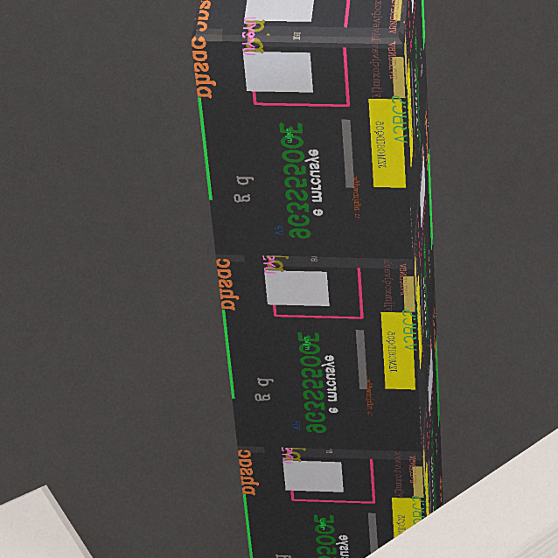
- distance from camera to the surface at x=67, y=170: 825 mm
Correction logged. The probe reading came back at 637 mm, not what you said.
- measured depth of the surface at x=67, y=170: 637 mm
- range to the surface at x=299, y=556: 524 mm
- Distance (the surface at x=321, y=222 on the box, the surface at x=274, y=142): 17 mm
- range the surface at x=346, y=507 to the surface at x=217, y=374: 89 mm
